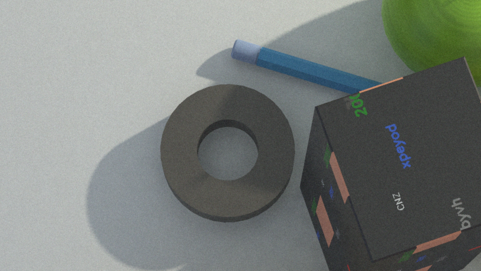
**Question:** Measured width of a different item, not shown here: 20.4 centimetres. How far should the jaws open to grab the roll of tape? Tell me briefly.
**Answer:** Maybe 6.9 centimetres.

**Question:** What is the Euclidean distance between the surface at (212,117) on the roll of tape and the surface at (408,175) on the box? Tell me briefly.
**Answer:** It comes to 20.6 centimetres.

